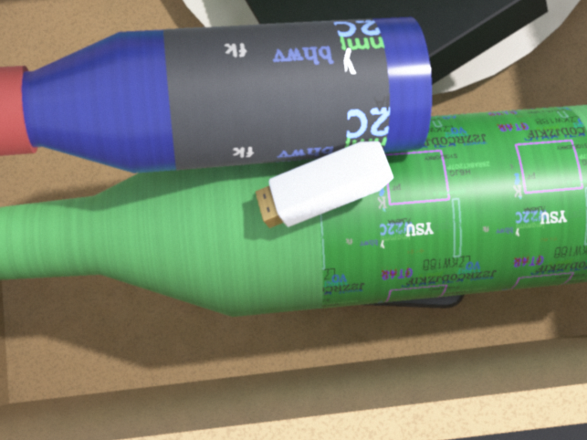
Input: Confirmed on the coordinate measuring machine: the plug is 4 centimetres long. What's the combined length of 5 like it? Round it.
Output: That comes to 20 centimetres.
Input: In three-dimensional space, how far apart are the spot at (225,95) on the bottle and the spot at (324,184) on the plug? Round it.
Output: I get 4 centimetres.
